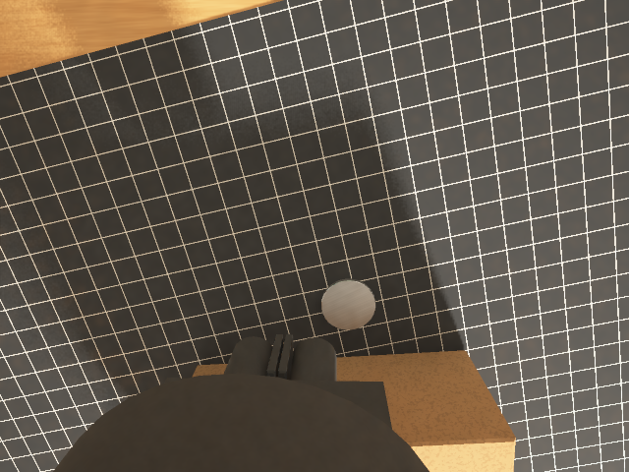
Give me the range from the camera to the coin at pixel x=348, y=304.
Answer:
Roughly 16.7cm
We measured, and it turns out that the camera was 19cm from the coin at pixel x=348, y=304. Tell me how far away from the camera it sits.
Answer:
19cm
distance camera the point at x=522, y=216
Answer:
Roughly 18cm
